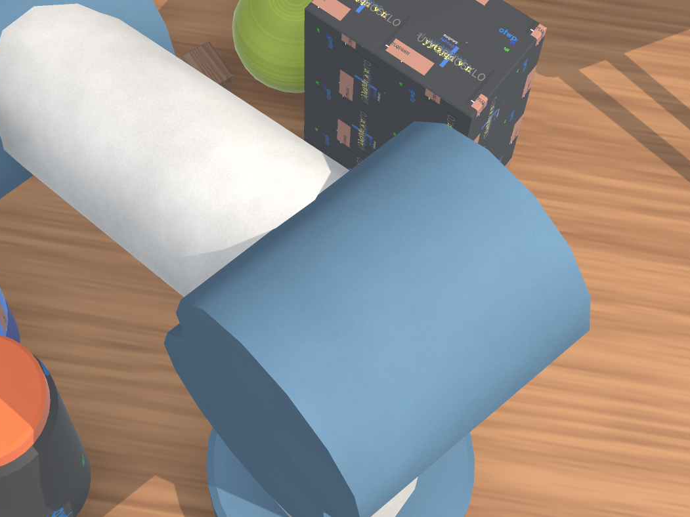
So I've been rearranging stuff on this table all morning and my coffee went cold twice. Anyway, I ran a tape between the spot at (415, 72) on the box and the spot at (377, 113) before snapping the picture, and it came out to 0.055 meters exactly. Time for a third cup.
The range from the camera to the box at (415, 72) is 0.706 meters.
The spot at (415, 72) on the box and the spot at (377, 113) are 0.055 meters apart.
